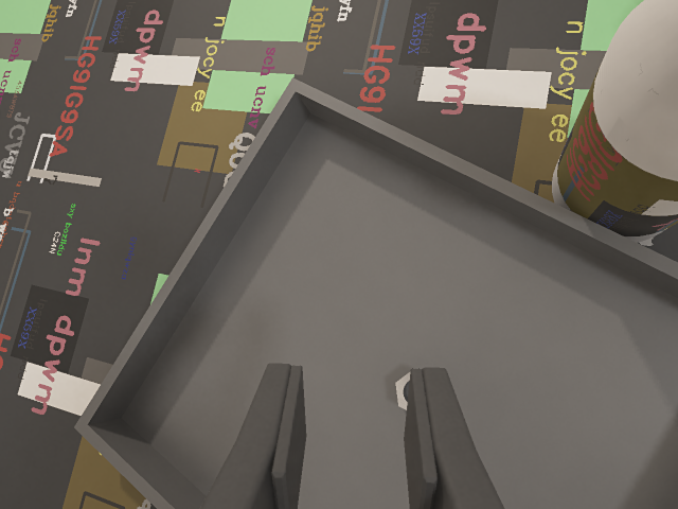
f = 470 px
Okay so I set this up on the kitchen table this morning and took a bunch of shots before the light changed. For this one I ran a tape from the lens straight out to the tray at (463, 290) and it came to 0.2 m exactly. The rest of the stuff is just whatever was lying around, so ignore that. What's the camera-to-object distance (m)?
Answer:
0.2 m
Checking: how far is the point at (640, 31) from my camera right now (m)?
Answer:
0.11 m
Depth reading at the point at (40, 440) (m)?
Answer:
0.25 m
